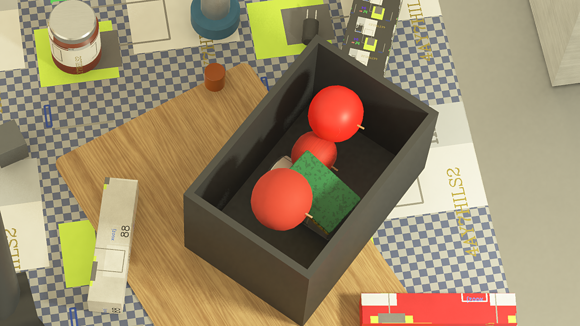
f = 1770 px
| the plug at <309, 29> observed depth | 8.5 feet |
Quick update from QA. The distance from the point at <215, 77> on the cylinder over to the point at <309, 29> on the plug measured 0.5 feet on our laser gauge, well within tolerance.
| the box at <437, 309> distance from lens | 7.3 feet |
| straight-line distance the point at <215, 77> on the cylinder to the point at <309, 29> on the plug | 0.5 feet |
